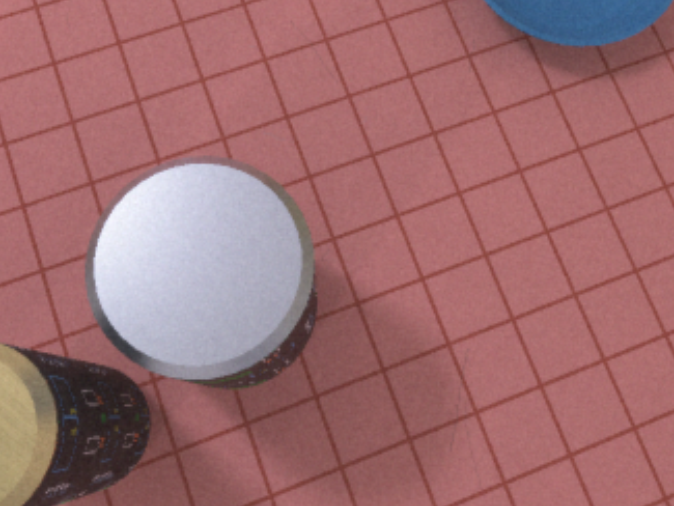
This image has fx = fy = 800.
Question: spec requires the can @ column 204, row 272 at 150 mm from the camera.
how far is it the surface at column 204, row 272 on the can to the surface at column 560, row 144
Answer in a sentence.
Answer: Measured point to point, the surface at column 204, row 272 on the can and the surface at column 560, row 144 are 206 mm apart.

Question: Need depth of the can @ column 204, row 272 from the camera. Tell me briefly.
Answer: The depth of the can @ column 204, row 272 is 261 mm.

